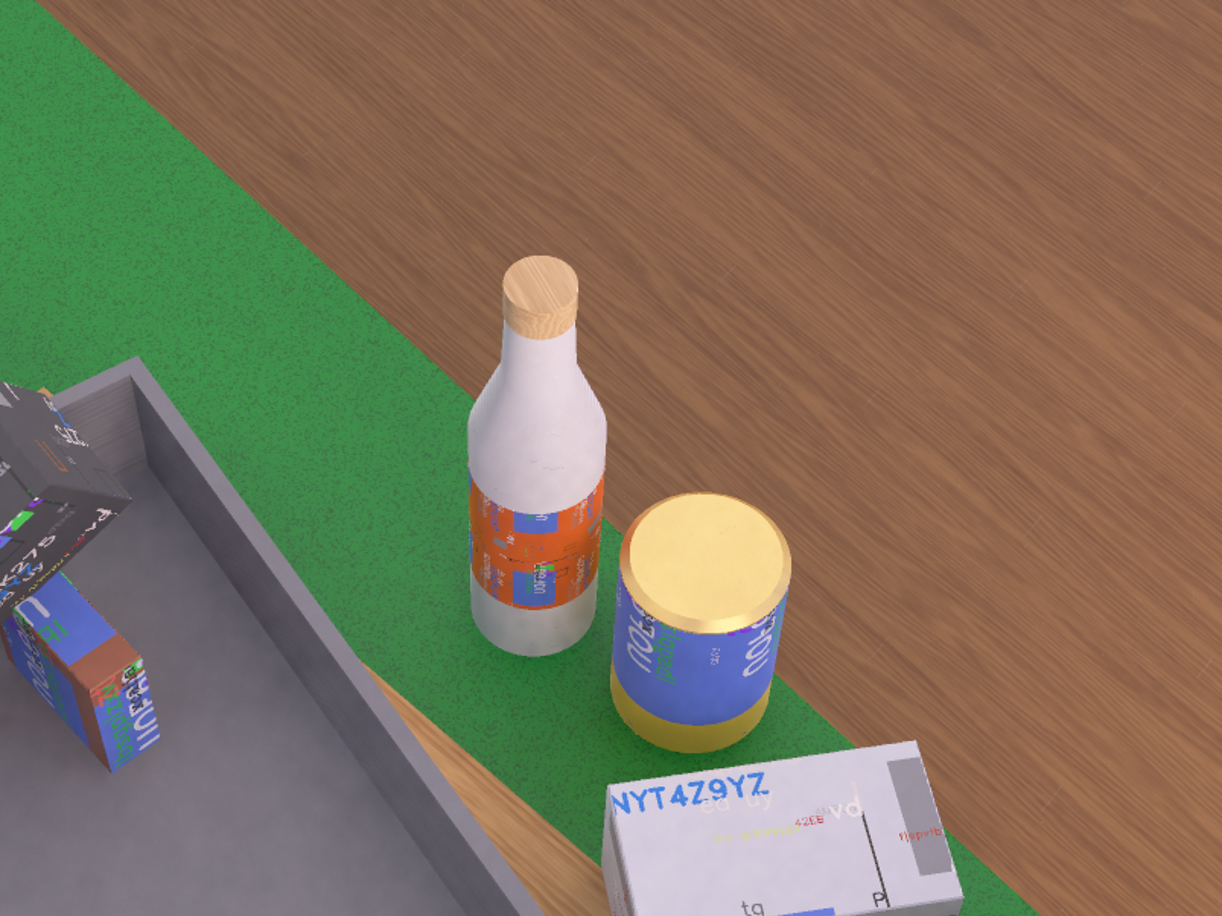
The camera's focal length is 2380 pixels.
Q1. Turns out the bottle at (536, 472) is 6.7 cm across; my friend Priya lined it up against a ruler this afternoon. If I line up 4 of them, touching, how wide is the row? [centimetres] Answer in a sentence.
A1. That would be 26.8 centimeters.

